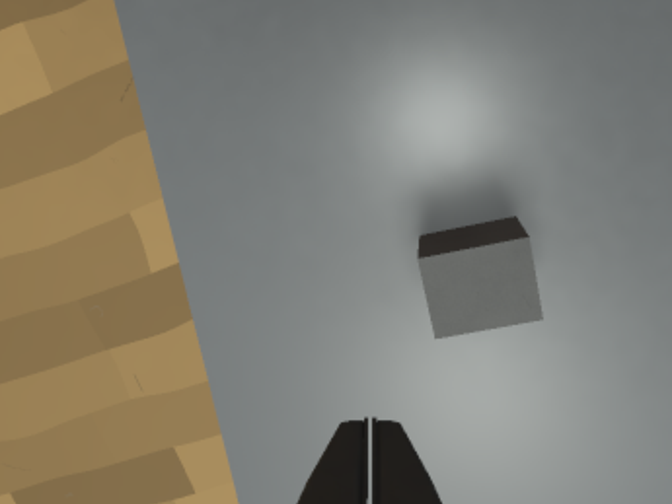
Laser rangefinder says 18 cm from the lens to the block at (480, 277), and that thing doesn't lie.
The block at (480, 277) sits 18 cm from the camera.
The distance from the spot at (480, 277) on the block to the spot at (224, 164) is 9.4 cm.
